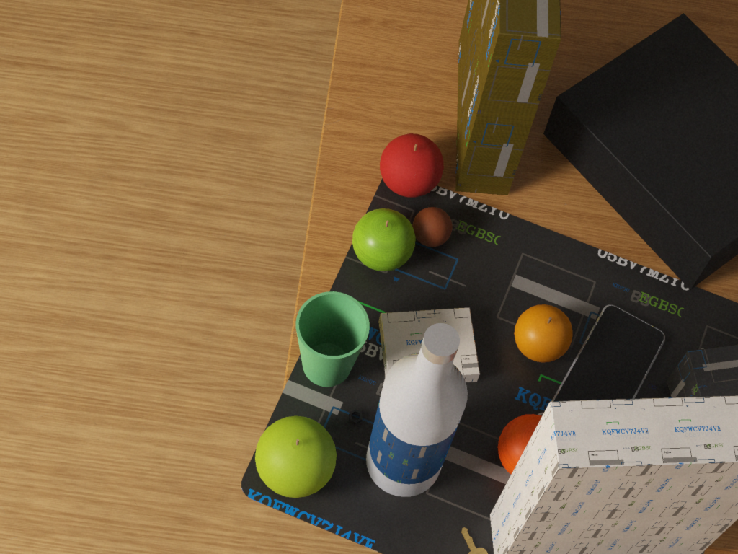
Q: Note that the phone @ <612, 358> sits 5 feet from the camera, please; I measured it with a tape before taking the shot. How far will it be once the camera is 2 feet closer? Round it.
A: That would be 3 feet.
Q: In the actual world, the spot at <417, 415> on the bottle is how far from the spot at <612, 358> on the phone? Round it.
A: Straight line: 1 foot.
